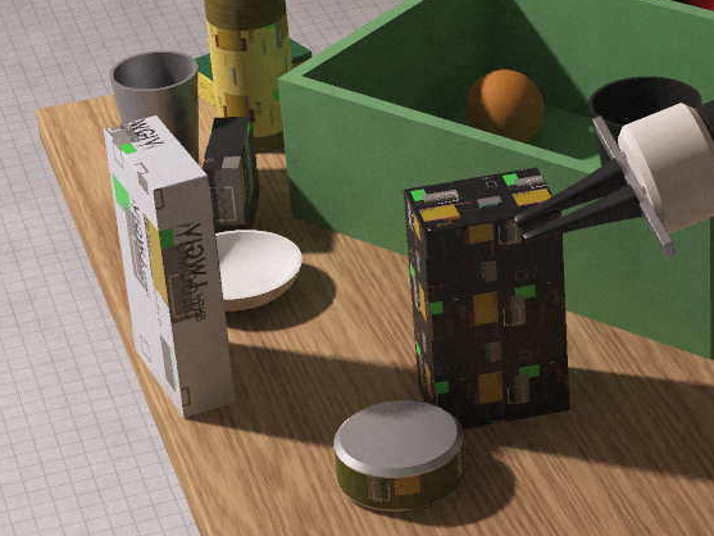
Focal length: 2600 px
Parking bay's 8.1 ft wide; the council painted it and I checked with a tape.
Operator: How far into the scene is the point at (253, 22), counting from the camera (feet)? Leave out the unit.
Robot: 6.7
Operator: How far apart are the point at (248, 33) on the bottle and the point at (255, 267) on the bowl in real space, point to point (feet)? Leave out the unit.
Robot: 0.7
